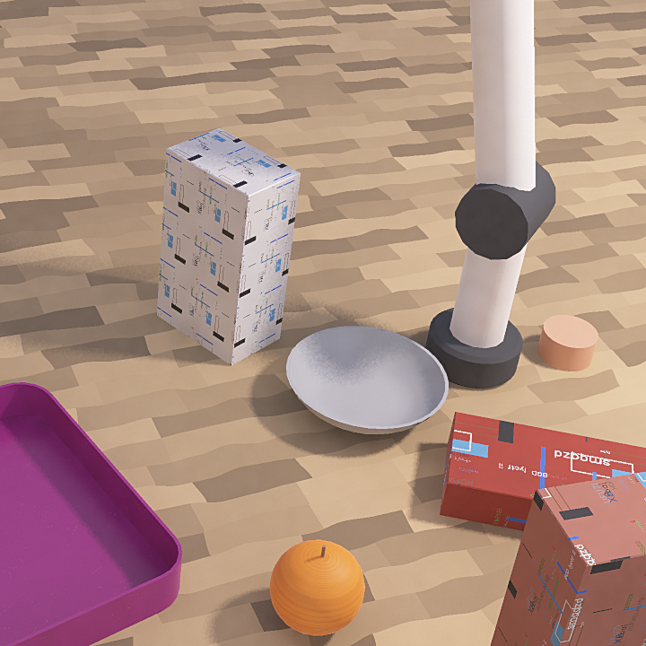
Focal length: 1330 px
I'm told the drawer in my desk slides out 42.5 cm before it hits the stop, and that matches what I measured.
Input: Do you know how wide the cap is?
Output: Approximately 5.1 cm
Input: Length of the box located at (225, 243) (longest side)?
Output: Approximately 18.9 cm
